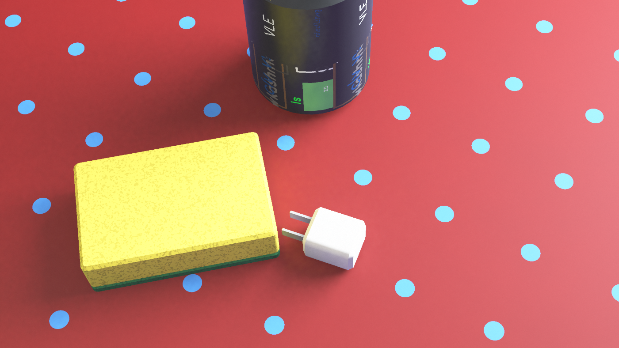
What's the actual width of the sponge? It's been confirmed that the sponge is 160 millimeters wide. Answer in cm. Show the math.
True size = 16.0 cm (from the question)
No estimate is needed, so the answer is 16.0 cm.
